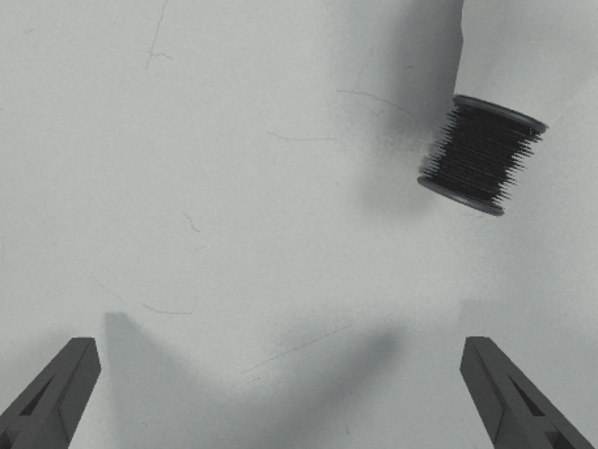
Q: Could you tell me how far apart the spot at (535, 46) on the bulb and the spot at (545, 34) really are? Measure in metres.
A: 0.002 m
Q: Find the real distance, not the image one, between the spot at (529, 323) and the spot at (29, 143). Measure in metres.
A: 0.116 m
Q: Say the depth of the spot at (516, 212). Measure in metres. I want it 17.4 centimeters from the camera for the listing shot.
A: 0.111 m
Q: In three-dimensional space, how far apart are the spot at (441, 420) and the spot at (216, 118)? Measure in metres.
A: 0.091 m
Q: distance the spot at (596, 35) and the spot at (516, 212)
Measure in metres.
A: 0.044 m
